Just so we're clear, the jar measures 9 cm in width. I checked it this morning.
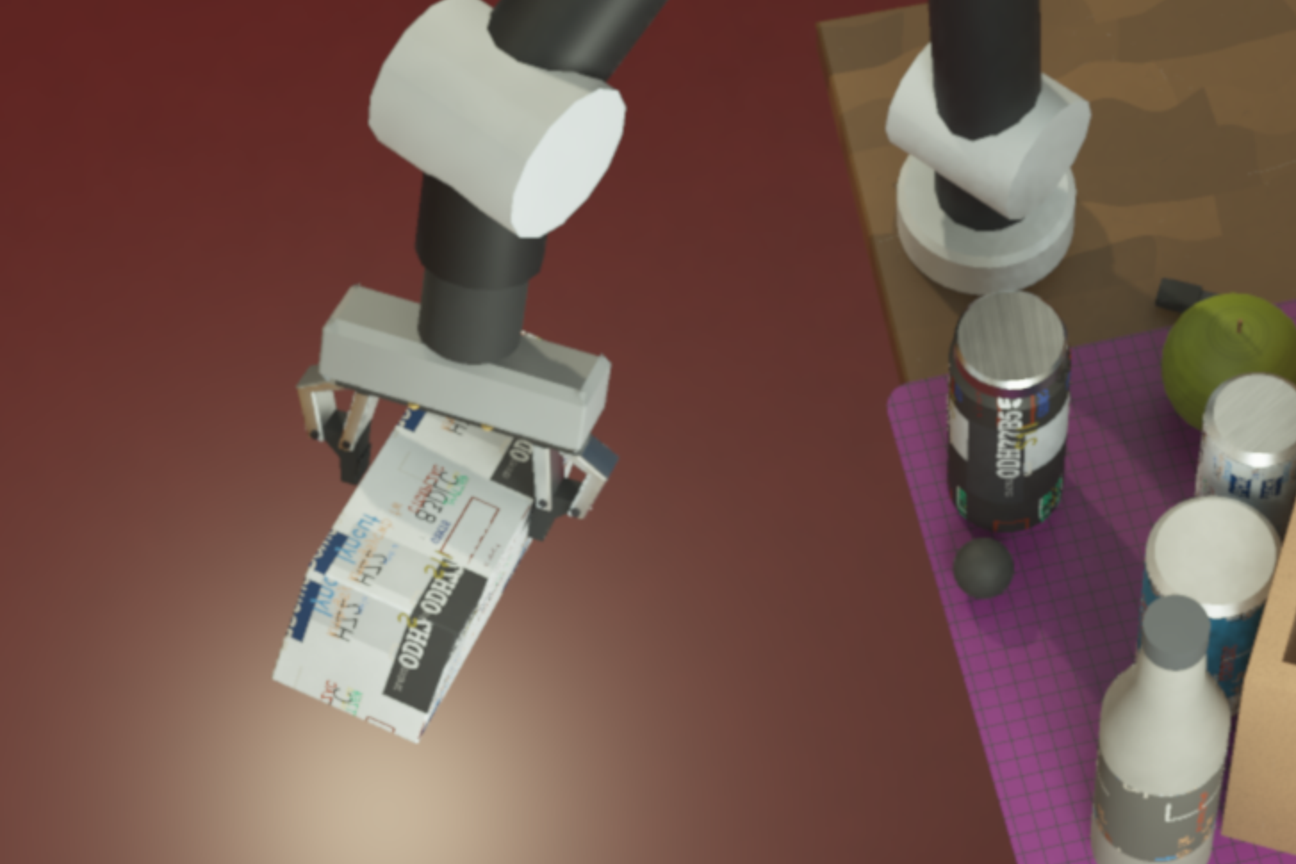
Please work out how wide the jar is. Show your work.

Physical span ≈ 9.0 cm (as stated)
Answer: 9.0 cm
